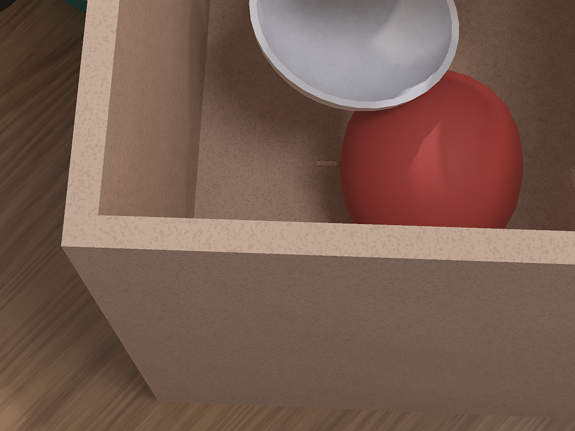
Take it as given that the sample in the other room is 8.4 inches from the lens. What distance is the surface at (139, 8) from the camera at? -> Seen from the camera, the surface at (139, 8) lies at a depth of 18.7 inches.
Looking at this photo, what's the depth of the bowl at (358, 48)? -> Relative to the camera, the bowl at (358, 48) sits at a depth of 23.1 inches.
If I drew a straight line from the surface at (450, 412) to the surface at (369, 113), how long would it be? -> In the real scene, the surface at (450, 412) and the surface at (369, 113) are separated by 5.3 inches, point to point.
